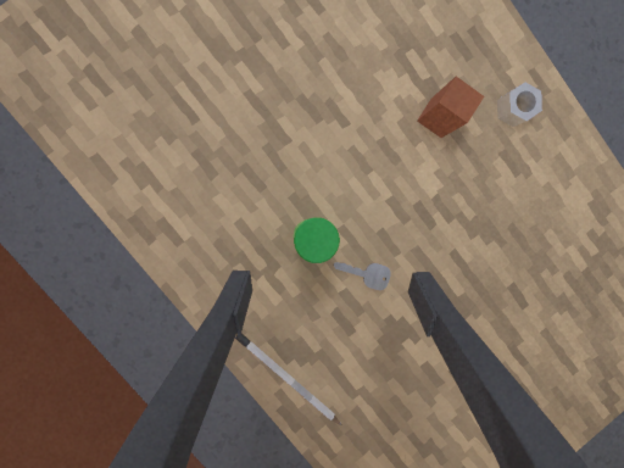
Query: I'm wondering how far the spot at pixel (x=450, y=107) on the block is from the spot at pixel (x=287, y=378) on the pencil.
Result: around 28.8 cm
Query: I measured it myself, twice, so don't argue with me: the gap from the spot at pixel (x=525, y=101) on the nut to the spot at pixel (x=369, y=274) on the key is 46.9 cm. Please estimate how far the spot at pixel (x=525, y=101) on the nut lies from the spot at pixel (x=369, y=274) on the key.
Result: 46.9 cm
